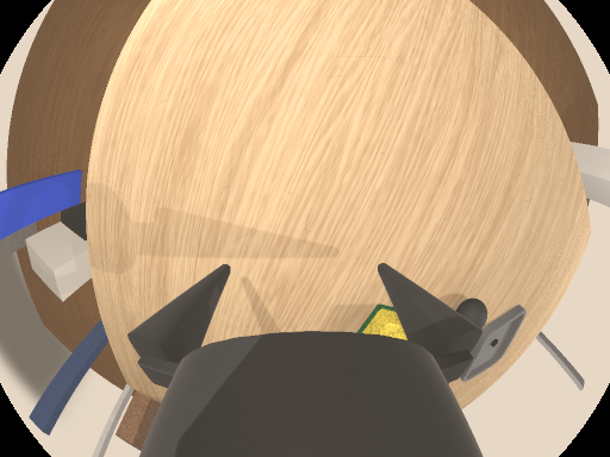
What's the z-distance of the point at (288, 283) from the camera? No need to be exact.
It's about 6 inches away.
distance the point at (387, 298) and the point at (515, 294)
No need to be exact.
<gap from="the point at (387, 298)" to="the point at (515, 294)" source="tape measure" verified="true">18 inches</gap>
It comes to 18 inches.
